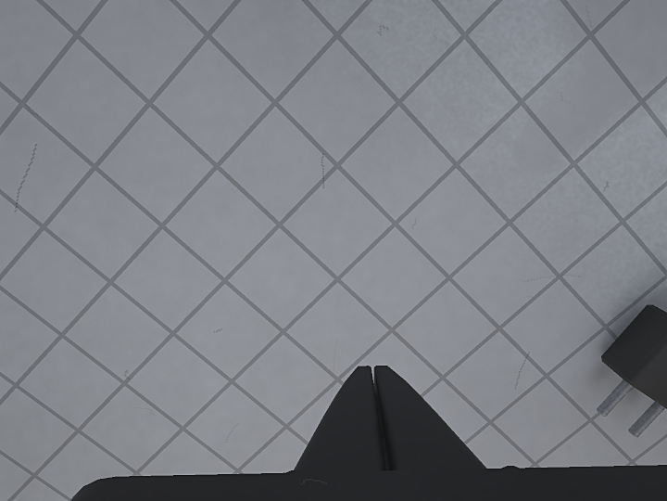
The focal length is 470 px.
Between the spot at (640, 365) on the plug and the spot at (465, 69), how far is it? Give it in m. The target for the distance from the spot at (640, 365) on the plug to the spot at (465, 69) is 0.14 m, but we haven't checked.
0.134 m
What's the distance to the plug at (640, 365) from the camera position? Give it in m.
0.185 m
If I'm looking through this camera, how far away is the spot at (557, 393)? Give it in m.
0.21 m
